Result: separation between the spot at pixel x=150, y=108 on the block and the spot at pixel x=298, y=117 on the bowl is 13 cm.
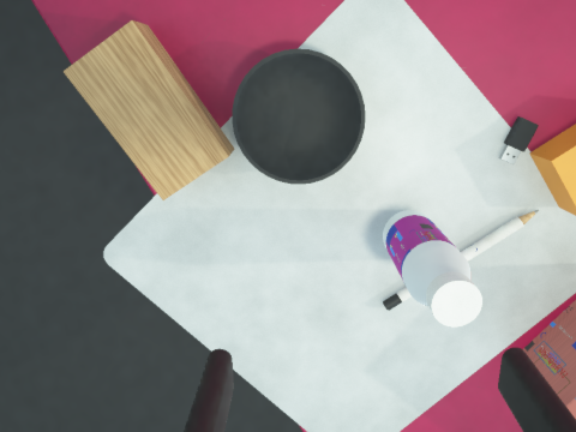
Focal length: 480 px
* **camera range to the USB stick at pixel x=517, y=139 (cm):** 45
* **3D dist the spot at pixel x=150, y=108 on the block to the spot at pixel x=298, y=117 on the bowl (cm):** 13
